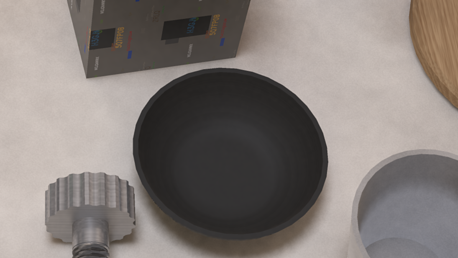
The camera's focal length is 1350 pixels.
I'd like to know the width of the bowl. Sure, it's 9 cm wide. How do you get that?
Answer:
Physical span = 9.0 cm (your figure)
No estimate is needed, so the answer is 9.0 cm.
